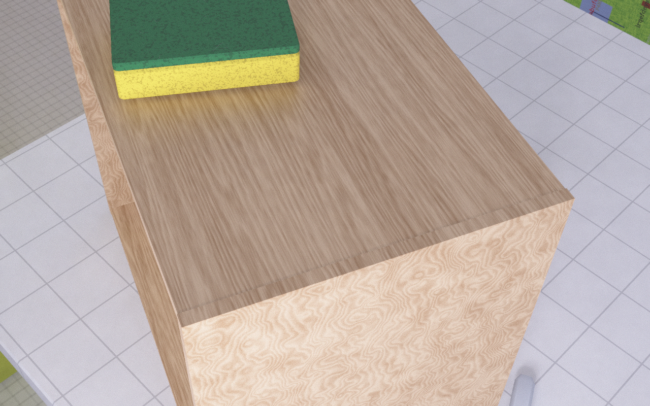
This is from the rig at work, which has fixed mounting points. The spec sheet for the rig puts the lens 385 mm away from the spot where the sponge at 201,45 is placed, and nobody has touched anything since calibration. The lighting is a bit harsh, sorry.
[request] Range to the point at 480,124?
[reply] 387 mm
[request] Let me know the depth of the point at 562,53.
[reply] 753 mm
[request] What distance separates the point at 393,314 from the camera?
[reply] 366 mm
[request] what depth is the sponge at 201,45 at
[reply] 385 mm
